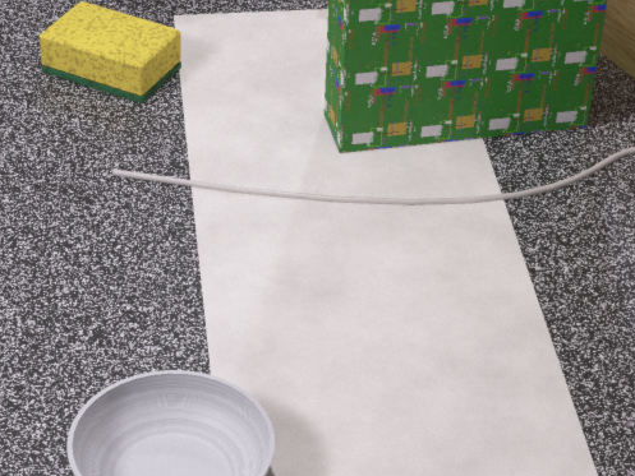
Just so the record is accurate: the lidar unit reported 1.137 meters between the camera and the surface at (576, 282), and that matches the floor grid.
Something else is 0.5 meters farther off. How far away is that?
1.637 meters
